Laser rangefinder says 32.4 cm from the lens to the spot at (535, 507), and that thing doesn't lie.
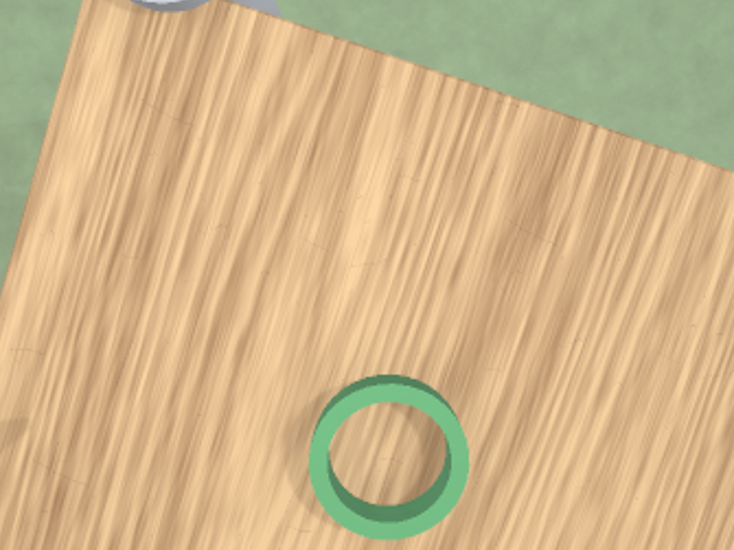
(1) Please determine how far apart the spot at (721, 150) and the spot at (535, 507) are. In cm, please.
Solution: 89.9 cm
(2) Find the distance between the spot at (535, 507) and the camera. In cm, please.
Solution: 32.4 cm
